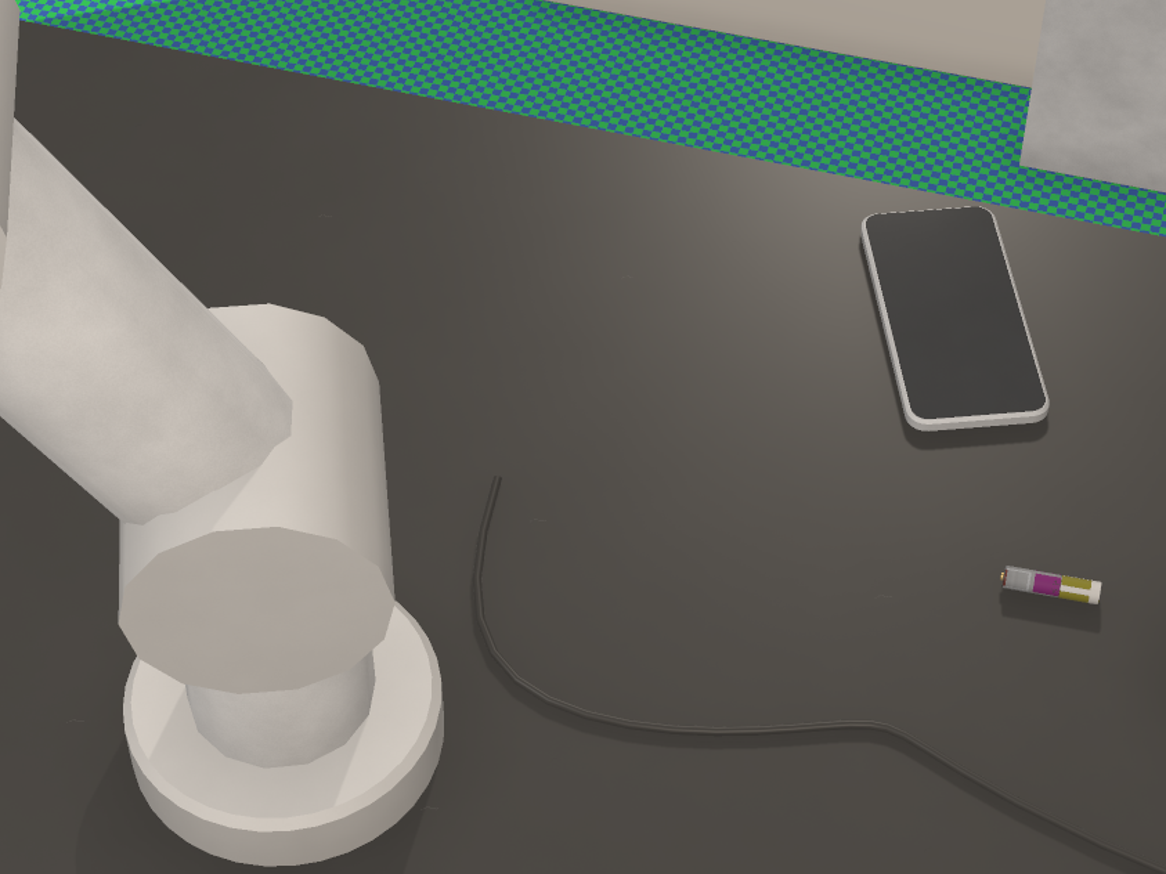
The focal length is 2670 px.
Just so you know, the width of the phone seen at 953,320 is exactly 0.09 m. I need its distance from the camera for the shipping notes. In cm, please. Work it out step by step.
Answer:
Real span ≈ 9.0 cm (from the question)
Endpoints: (886, 334), (1019, 302)
Span in pixels = √((1019 - 886)² + (334 - 302)²) = 137 px
Depth = focal length × real span / span in pixels = 2670 × 9.0 / 137 = 175.4 cm
